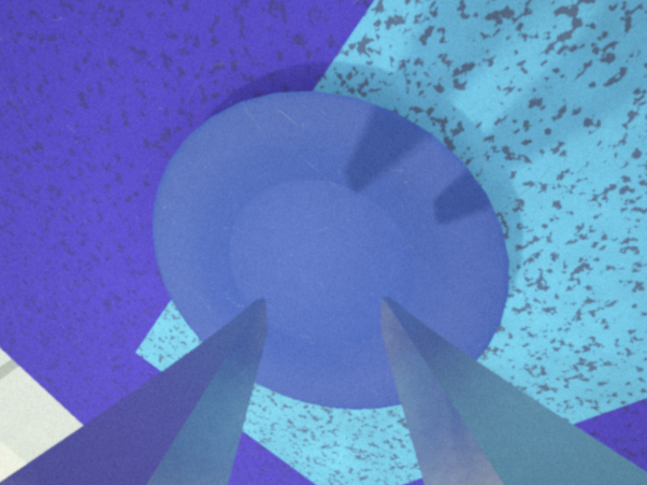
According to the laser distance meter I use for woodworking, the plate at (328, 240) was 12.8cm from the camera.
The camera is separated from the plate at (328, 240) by 12.8cm.
